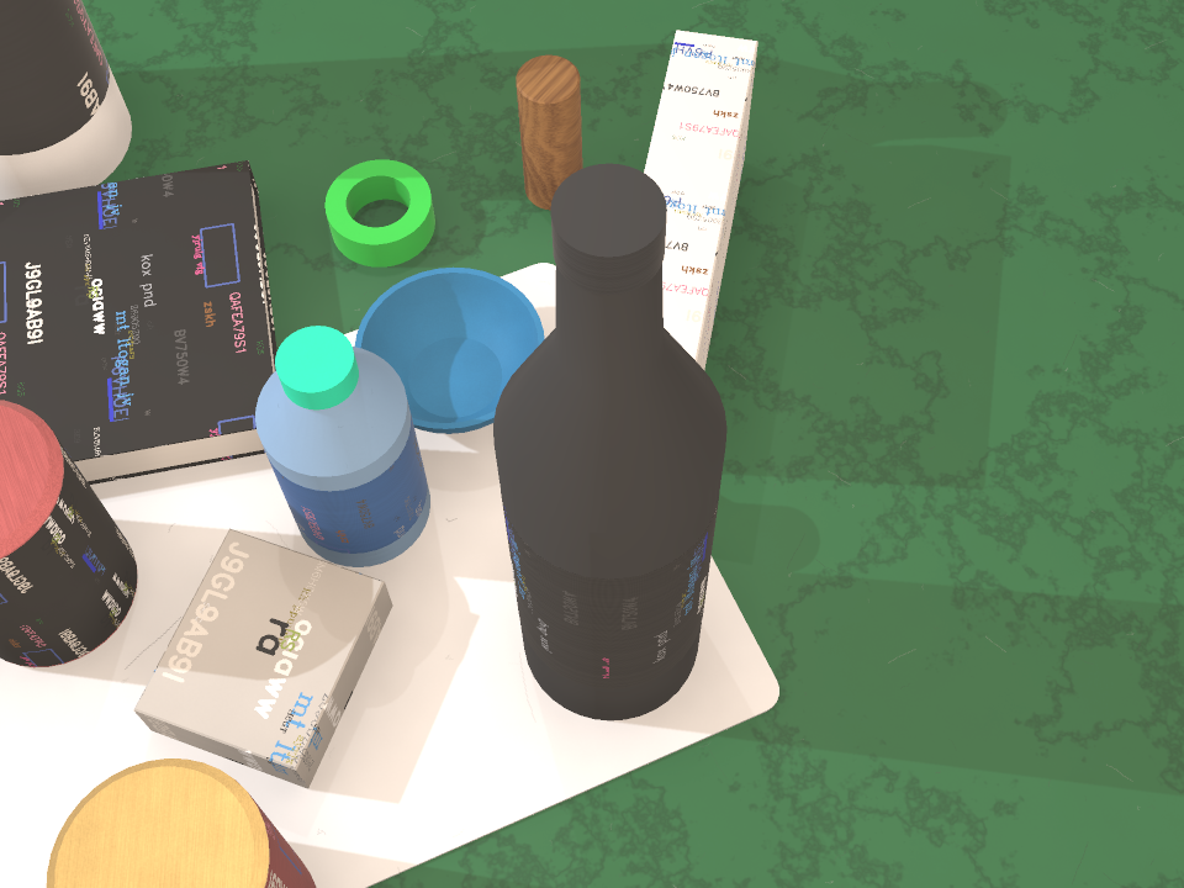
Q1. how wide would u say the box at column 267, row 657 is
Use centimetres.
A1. That'd be about 7.7 cm.

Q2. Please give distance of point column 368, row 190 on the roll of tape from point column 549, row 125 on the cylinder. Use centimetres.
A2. About 11 cm apart.

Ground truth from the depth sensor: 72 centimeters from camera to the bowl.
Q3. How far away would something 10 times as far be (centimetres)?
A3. That would be 720 cm.

